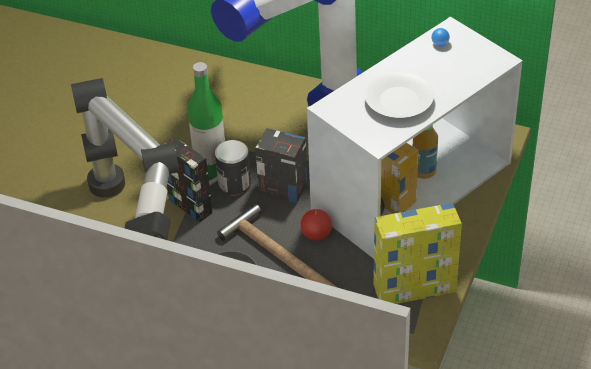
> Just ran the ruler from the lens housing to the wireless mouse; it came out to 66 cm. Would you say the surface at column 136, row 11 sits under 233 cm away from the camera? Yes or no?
No.
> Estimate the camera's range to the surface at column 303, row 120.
The surface at column 303, row 120 has a depth from the camera of 316 cm.
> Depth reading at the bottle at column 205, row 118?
Measured from the camera, the bottle at column 205, row 118 is 291 cm away.
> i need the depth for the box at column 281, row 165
The camera sees the box at column 281, row 165 at a depth of 290 cm.
